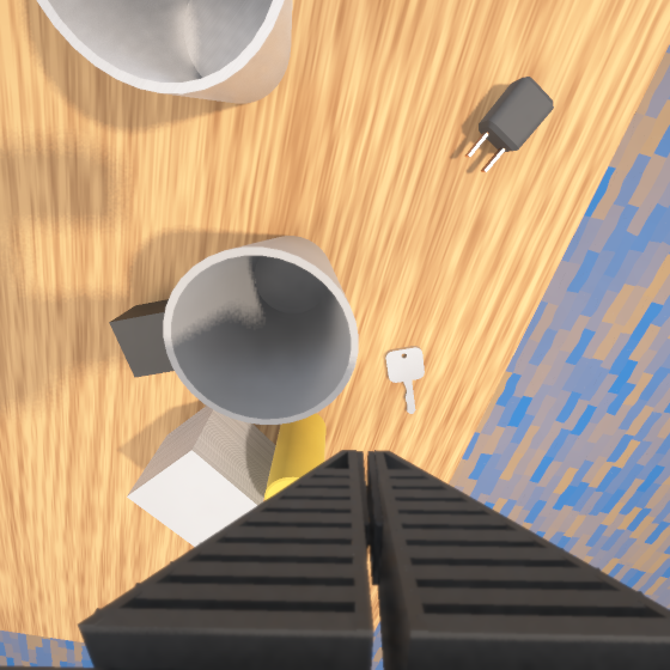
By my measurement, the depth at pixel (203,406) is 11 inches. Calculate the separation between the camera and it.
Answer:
11 inches
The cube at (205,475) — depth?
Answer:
About 8.9 inches
